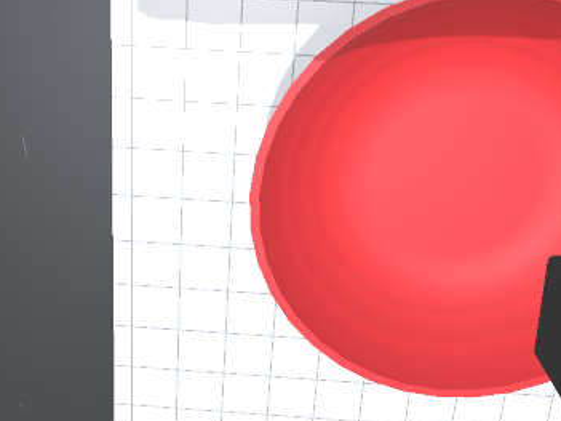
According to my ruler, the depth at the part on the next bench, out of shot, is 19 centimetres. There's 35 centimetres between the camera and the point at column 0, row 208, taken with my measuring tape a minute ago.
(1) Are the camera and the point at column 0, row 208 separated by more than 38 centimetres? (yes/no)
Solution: No.
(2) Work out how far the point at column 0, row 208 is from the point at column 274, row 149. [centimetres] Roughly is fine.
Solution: 13 centimetres.
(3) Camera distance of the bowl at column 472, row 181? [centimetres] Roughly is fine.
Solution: 34 centimetres.
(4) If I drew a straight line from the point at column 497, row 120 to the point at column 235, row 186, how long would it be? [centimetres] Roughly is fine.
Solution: 11 centimetres.
